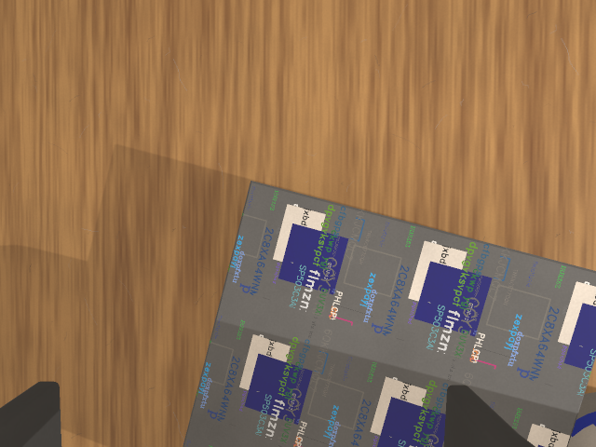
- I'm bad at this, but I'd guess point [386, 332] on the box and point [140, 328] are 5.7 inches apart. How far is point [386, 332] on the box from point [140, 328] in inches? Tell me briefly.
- ~5.3 inches
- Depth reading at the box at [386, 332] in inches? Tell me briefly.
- 6.3 inches or so.
